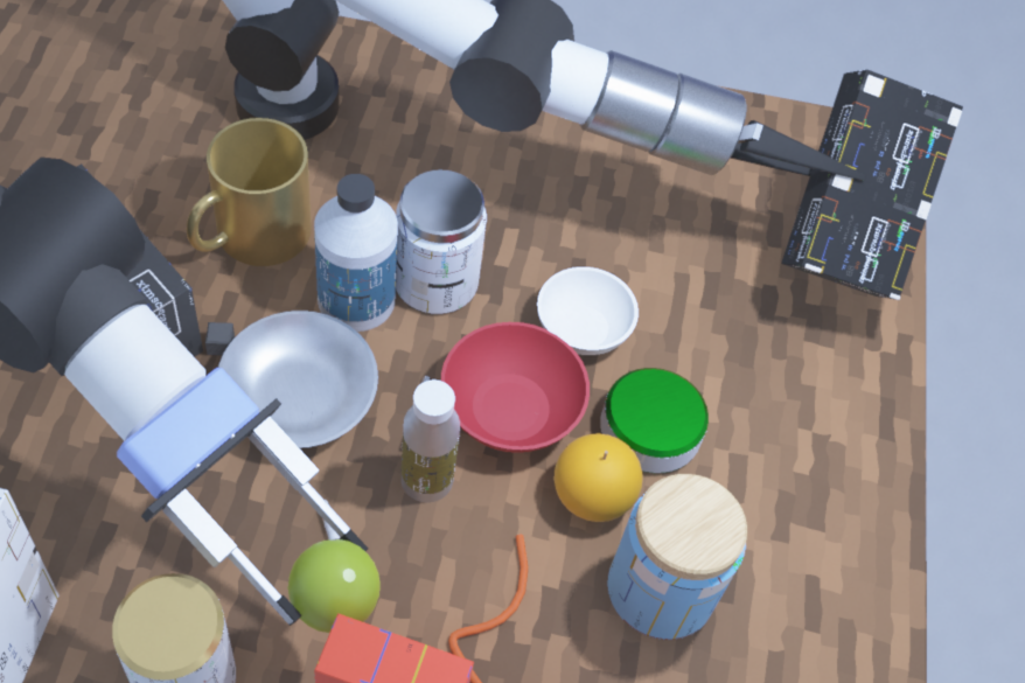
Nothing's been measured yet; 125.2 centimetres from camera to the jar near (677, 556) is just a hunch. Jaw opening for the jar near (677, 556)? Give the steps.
Distance ≈ 91.0 cm
Endpoints: (623, 533), (730, 579)
Span in the image = √((730 - 623)² + (579 - 533)²) = 116 px
Focal length ≈ 1300 px
Physical span = distance × span in the image / focal length = 91.0 × 116 / 1300 = 8.1 cm
